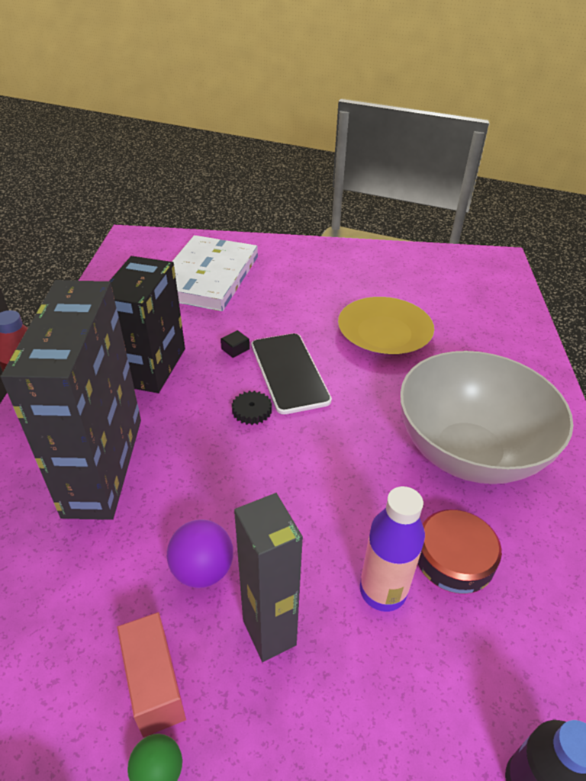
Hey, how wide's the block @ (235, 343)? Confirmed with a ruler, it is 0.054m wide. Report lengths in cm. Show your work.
Real span = 5.4 cm (given)
Answer: 5.4 cm
